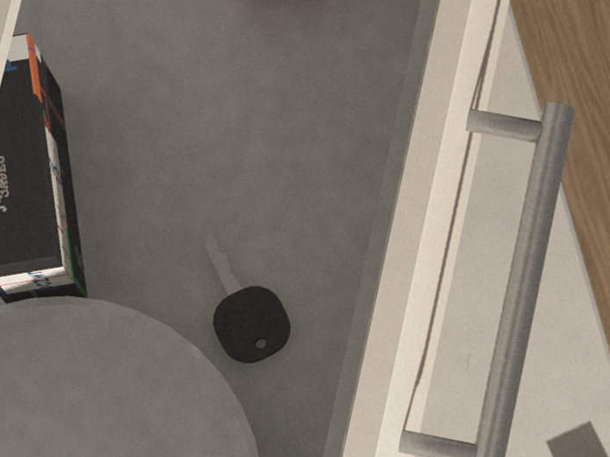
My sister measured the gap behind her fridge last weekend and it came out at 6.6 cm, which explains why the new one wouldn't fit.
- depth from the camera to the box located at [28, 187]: 106 cm
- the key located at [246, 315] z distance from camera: 111 cm
